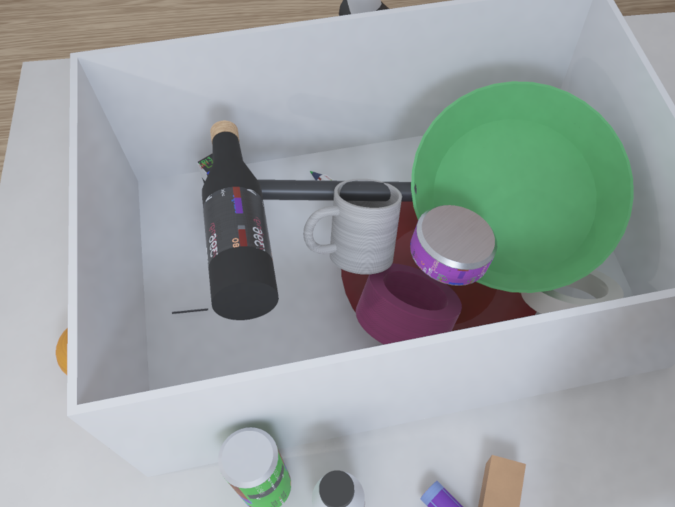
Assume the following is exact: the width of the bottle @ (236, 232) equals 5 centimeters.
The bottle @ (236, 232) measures 5 centimeters across.
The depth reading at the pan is 67 centimeters.
